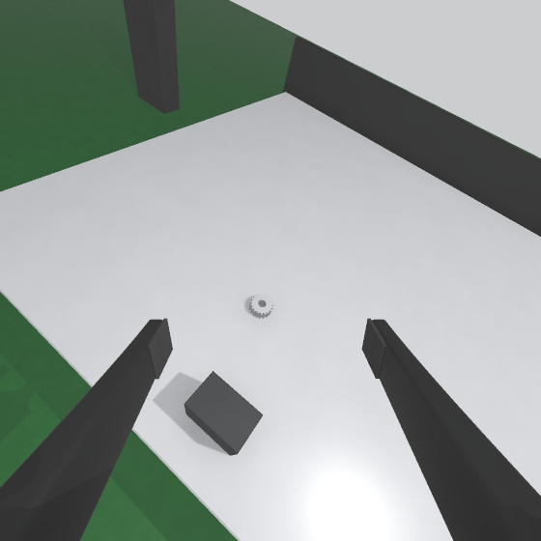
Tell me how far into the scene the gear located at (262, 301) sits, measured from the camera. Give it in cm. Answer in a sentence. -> The gear located at (262, 301) is at a depth of 43.2 cm.
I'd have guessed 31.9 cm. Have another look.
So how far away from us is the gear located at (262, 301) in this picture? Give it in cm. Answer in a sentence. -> The camera is separated from the gear located at (262, 301) by 43.2 cm.
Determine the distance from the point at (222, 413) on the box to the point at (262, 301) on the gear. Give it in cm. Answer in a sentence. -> The distance from the point at (222, 413) on the box to the point at (262, 301) on the gear is 18.9 cm.
